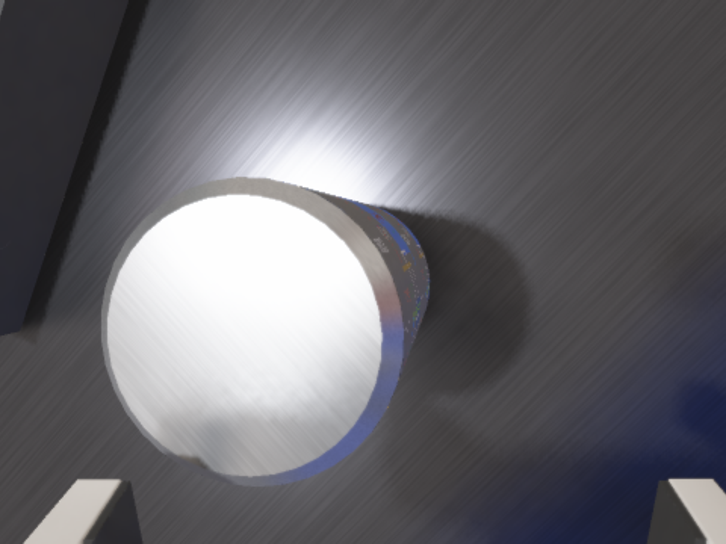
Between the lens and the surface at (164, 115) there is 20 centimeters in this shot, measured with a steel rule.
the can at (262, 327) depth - 9.6 centimeters
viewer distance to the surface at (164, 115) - 20 centimeters
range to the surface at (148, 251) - 9.8 centimeters
